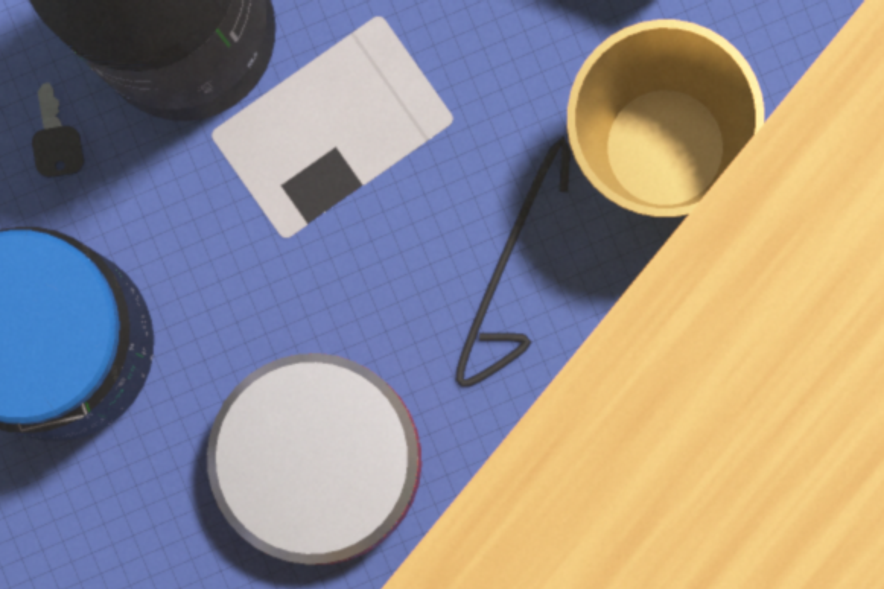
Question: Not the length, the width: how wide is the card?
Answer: 0.05 metres.

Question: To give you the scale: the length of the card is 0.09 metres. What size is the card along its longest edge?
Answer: 0.09 metres.

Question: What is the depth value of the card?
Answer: 1.68 metres.

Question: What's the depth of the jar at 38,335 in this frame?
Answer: 1.57 metres.

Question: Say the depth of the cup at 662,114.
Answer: 1.67 metres.

